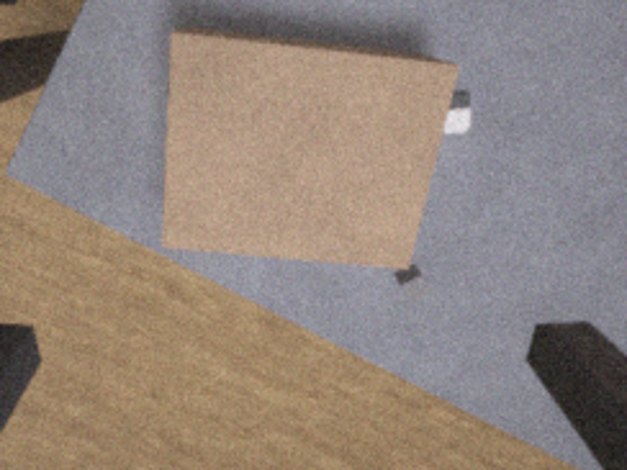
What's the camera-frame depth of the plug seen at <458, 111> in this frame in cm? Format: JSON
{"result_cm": 43}
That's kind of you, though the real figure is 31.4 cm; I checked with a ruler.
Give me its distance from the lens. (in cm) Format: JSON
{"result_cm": 31.4}
